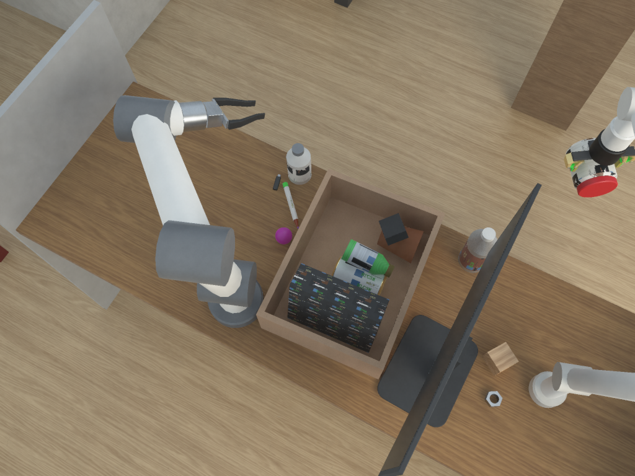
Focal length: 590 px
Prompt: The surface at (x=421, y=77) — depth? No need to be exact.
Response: Roughly 2.6 m from the viewpoint.

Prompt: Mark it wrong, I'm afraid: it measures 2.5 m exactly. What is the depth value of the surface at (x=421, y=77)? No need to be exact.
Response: Based on your figure, 2.5 m.

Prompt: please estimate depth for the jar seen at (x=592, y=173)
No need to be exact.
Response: Depth: 1.2 m.

